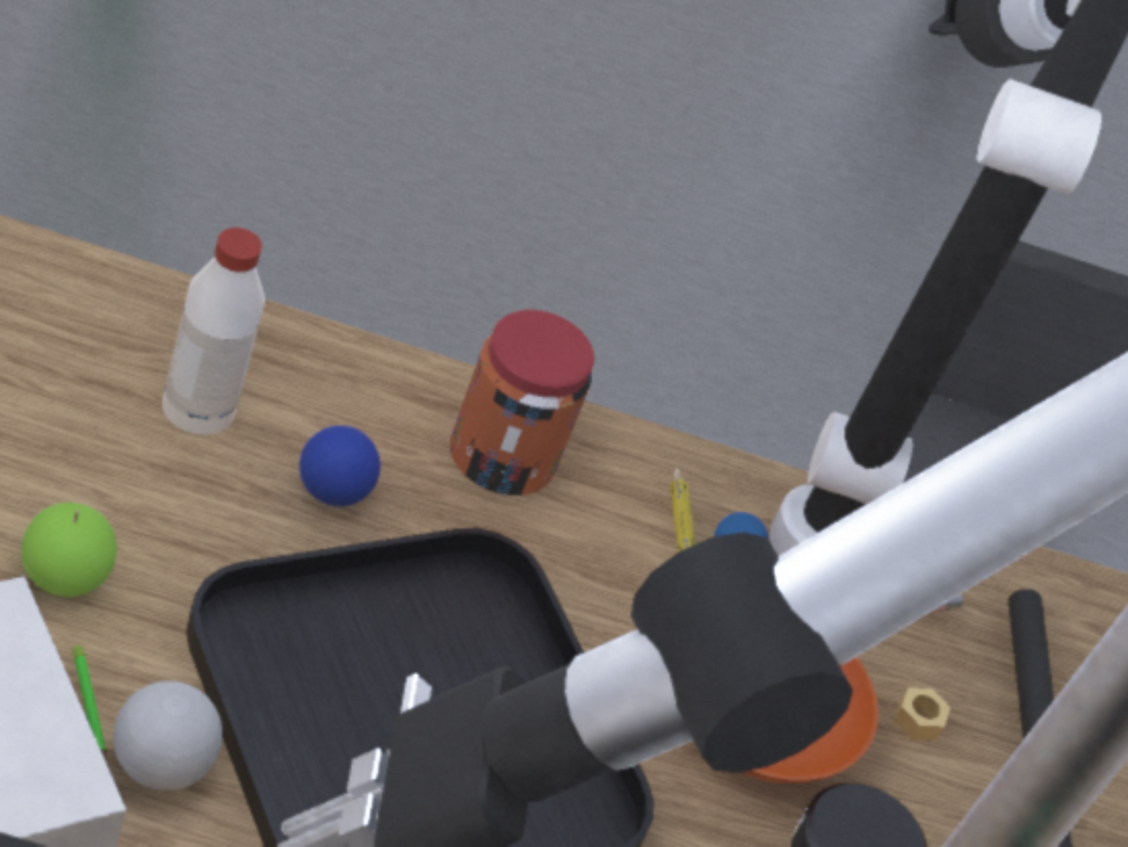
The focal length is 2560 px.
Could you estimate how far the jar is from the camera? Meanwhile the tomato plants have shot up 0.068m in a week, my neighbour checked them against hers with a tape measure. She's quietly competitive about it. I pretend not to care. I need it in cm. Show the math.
Actual size ≈ 7.8 cm
Edge pixels: (471, 381), (574, 423)
Size in pixels = √((574 - 471)² + (423 - 381)²) = 111 px
Depth = focal length × actual size / size in pixels = 2560 × 7.8 / 111 = 179.9 cm
